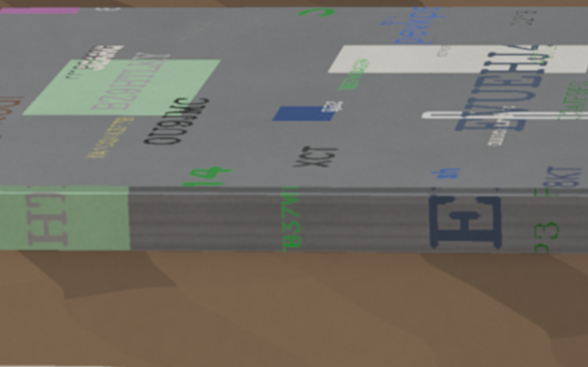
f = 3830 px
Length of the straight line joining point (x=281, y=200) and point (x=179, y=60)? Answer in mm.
About 93mm
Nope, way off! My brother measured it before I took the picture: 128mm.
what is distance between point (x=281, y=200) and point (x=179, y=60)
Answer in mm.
128mm
